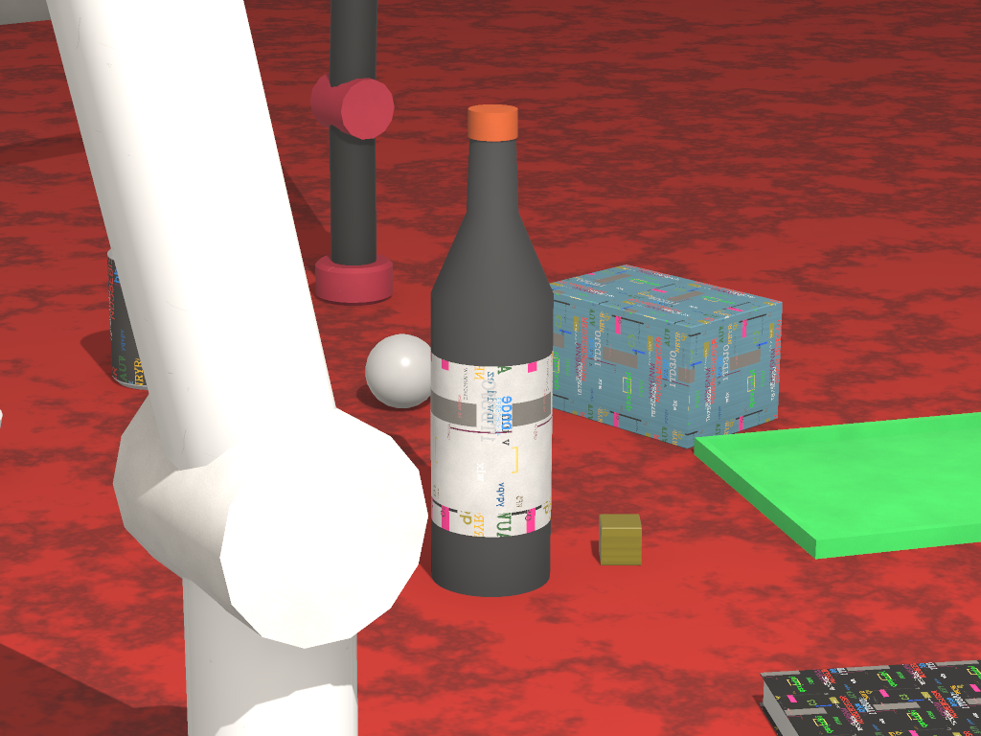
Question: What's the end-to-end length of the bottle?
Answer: 0.31m

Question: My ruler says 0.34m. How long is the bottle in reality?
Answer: 0.34m

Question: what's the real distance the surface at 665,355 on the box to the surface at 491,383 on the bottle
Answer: 0.38m

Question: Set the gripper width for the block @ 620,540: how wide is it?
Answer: 0.03m

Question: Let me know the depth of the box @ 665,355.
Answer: 1.93m

